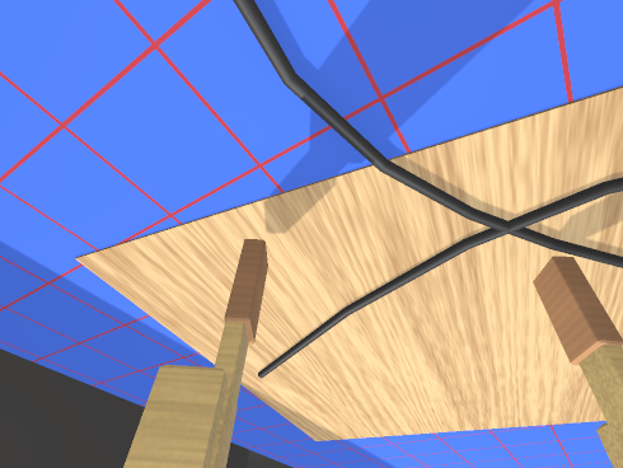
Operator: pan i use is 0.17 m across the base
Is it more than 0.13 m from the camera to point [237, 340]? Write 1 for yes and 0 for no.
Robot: 0
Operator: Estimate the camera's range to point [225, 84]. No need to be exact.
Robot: 0.1 m
